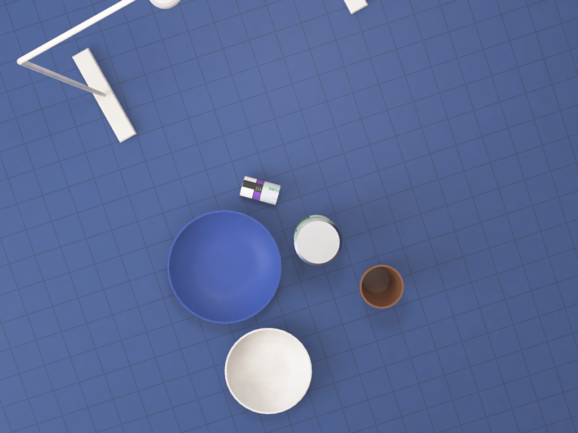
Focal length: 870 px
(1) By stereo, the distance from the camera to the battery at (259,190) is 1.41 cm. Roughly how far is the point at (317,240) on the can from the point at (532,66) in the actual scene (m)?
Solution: Estimated: 0.47 metres.
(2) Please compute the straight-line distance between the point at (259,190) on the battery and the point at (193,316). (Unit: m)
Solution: That's roughly 0.24 metres.
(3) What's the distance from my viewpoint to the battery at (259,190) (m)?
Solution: It looks closer to 1.41 metres, so I'd double-check that 1.41 cm.
